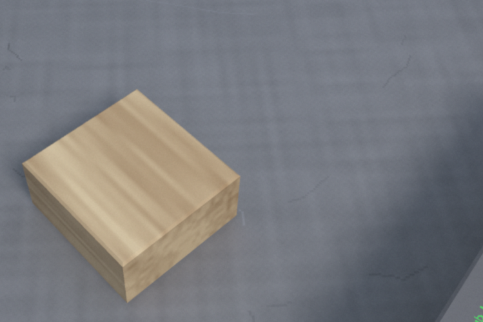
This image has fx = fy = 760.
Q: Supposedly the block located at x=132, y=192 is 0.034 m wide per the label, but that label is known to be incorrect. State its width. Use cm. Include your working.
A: Depth: about 20.6 cm
Edges: (67, 239), (194, 137)
Apparent size = sqrt((194 - 67)^2 + (239 - 137)^2) = 163 px
Actual size = depth * apparent size / focal length = 20.6 * 163 / 760 = 4.4 cm
